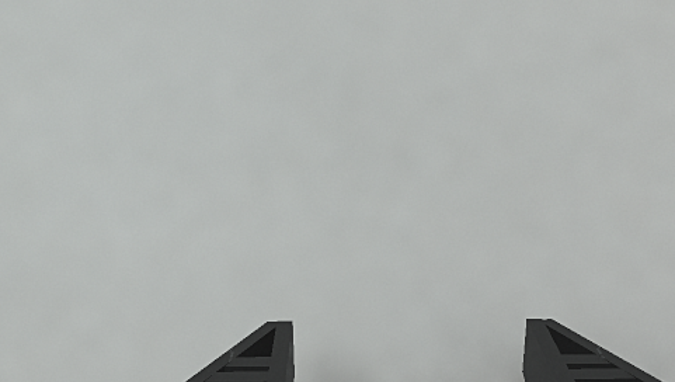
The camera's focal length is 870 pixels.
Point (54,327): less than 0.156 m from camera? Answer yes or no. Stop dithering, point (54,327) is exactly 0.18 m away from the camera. no
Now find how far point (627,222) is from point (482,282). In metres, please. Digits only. 0.03
